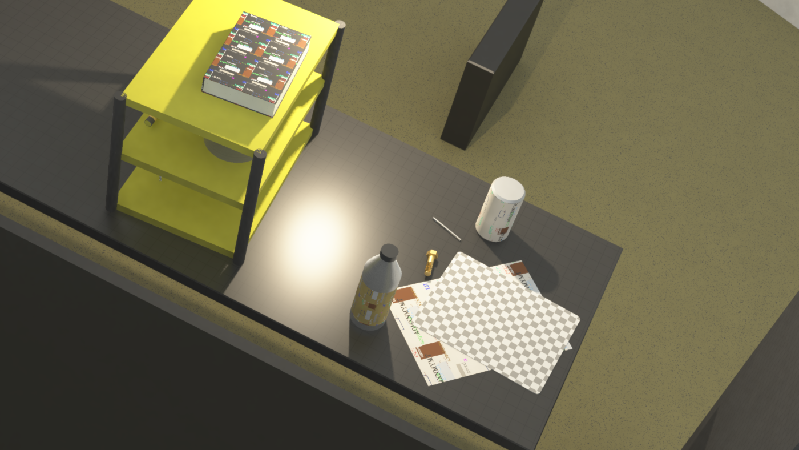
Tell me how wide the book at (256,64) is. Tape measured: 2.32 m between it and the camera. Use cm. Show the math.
Distance: about 232.0 cm (given)
Edge pixels: (220, 50), (293, 77)
Apparent size = sqrt((293 - 220)^2 + (77 - 50)^2) = 78 px
Focal length: about 1310 px
Physical size = distance * apparent size / focal length = 232.0 * 78 / 1310 = 13.8 cm
